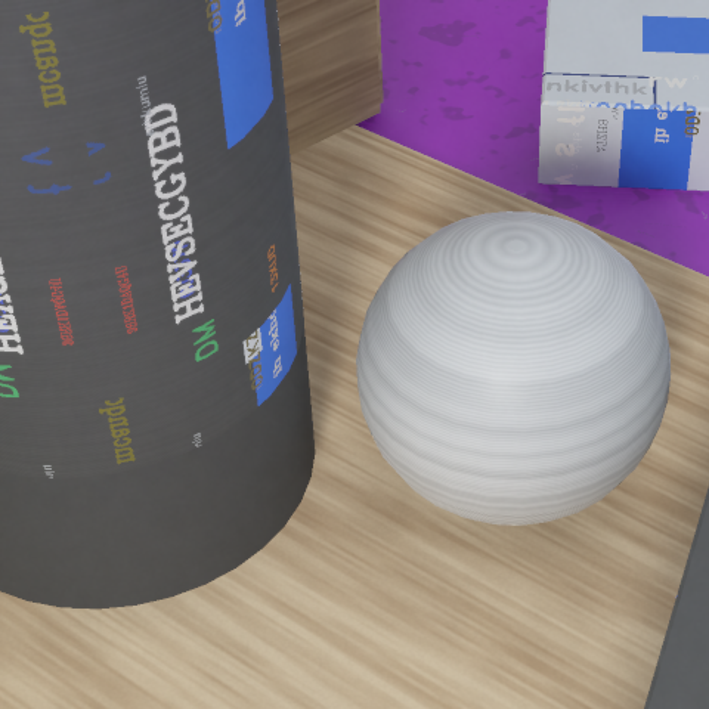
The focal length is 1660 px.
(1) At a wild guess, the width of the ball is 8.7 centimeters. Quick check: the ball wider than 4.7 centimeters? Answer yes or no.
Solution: Yes
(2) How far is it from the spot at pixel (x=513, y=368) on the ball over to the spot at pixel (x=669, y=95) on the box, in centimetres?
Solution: 15.1
